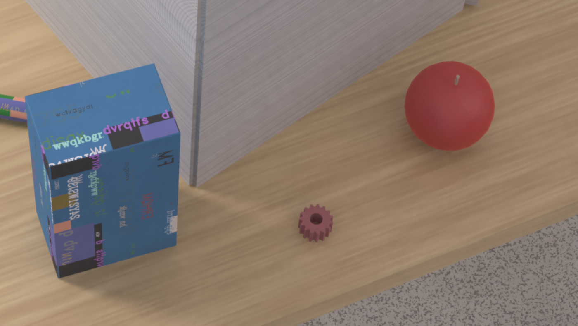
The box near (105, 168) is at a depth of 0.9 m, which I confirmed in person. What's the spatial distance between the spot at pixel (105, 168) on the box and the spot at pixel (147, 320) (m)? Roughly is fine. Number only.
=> 0.1
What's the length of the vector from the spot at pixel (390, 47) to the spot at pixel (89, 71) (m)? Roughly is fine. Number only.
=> 0.2
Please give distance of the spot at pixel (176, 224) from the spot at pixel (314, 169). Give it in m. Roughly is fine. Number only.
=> 0.1
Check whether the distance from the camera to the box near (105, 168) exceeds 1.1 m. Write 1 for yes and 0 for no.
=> 0
